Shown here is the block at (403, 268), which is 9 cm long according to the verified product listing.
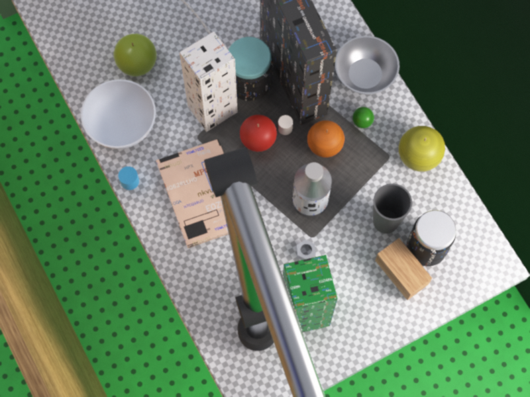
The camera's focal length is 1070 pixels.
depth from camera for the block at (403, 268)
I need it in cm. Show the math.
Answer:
Actual size ≈ 9.0 cm (your figure)
Edge pixels: (386, 247), (420, 290)
Apparent size = √((420 - 386)² + (290 - 247)²) = 55 px
Depth = focal length × actual size / apparent size = 1070 × 9.0 / 55 = 175.1 cm
